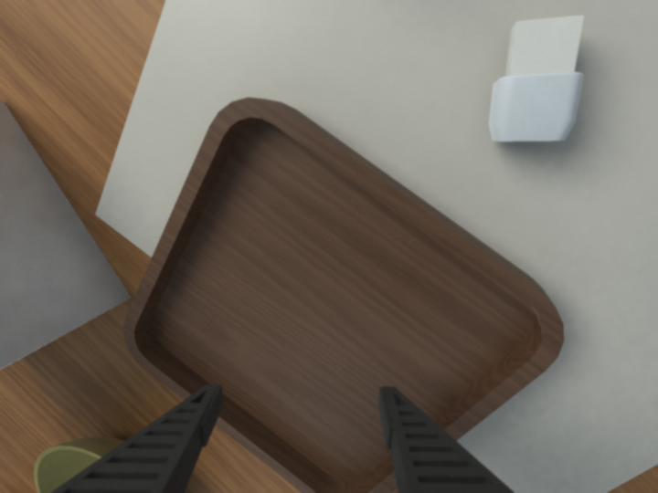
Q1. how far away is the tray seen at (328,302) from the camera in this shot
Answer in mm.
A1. about 174 millimetres

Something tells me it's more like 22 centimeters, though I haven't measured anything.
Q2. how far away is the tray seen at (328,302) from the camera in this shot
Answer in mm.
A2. about 174 millimetres

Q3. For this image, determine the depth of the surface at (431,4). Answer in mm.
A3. about 128 millimetres

